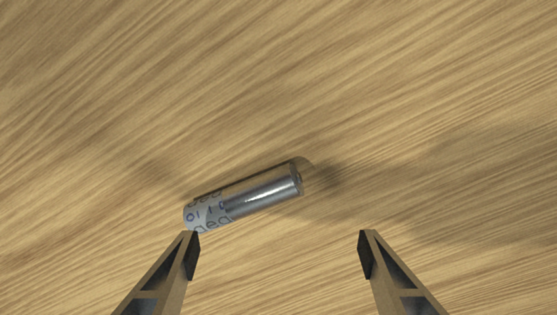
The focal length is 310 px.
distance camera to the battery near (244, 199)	120 mm
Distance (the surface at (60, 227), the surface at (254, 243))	93 mm
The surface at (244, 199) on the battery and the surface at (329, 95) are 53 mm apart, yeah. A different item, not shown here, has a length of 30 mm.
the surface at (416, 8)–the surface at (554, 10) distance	44 mm
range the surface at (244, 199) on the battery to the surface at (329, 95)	53 mm
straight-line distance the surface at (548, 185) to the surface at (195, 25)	163 mm
